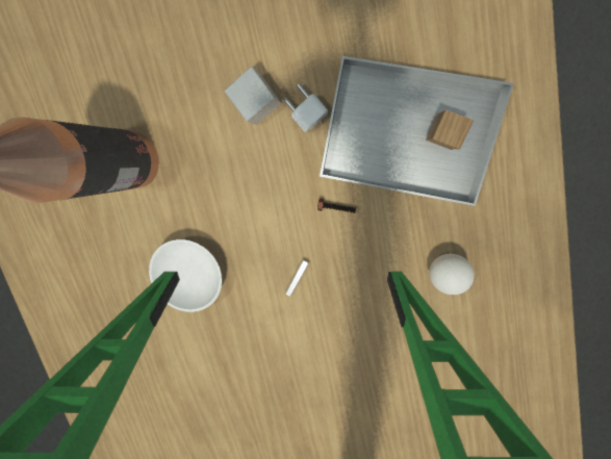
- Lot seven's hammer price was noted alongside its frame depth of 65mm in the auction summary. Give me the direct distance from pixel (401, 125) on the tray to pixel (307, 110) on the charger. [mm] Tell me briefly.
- Close to 97mm.
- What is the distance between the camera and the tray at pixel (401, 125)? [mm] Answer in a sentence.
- It's 315mm away.
